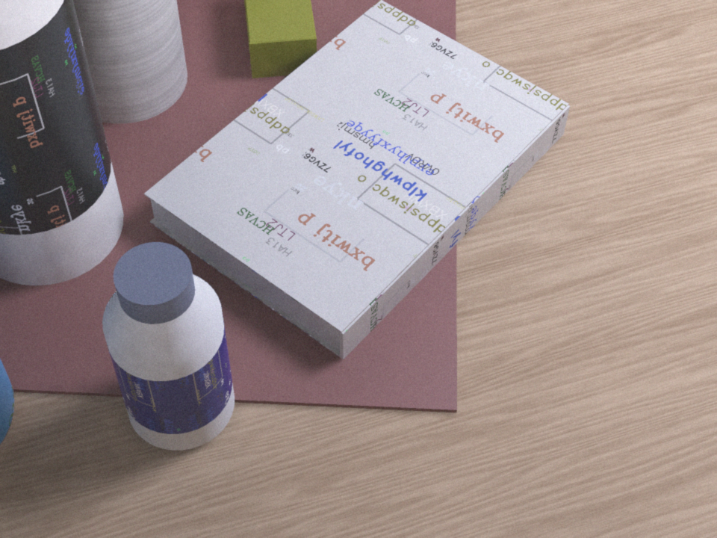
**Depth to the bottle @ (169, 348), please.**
about 0.46 m

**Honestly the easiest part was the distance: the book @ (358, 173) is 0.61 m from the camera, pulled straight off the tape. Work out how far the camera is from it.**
0.61 m

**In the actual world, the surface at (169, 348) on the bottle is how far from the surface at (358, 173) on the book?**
about 0.17 m

